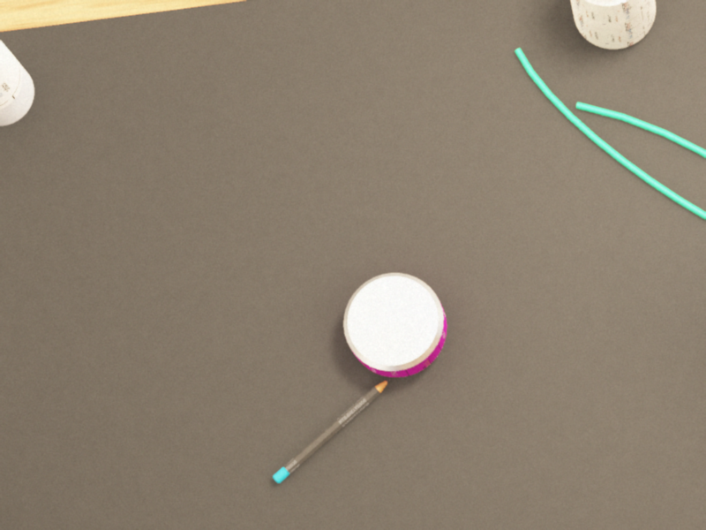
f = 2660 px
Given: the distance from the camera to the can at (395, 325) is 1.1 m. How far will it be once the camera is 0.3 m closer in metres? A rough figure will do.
0.8 m.
